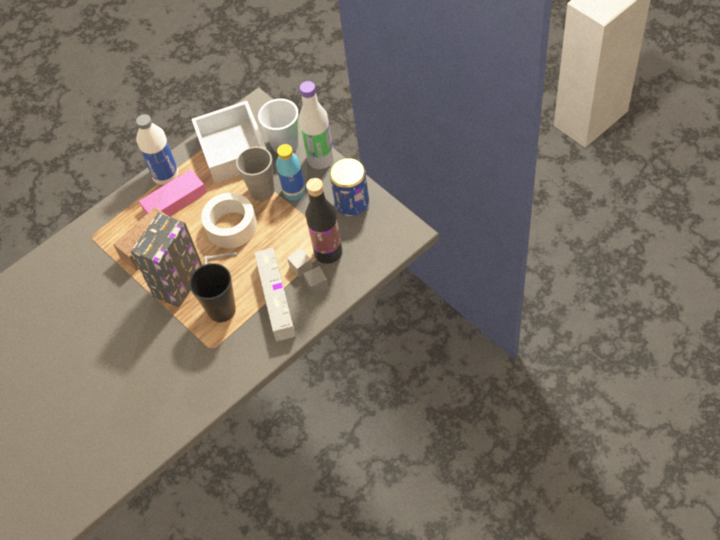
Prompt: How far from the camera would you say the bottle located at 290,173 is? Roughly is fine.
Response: 2.1 m

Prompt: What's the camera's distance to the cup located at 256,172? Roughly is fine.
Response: 2.2 m

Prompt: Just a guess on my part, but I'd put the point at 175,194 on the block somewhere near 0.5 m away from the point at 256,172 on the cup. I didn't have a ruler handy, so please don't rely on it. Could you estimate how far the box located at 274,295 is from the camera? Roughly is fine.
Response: 2 m

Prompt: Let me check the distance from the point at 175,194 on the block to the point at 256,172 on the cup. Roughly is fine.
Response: 0.2 m

